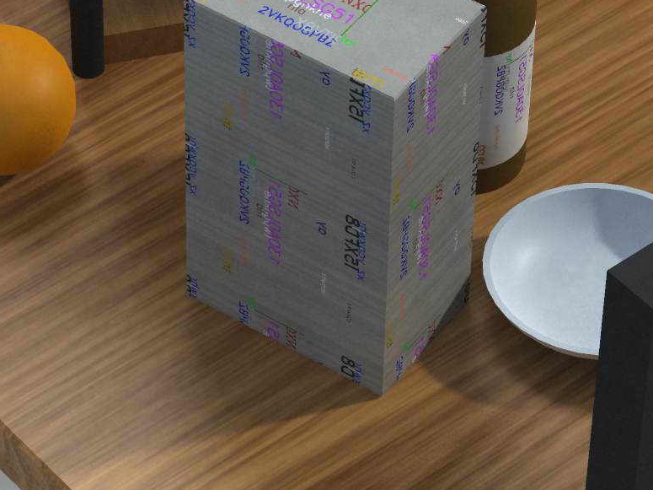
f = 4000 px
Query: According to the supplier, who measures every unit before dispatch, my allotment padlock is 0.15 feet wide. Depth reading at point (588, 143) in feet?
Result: 5.6 feet
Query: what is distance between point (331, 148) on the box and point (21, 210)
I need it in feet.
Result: 0.6 feet
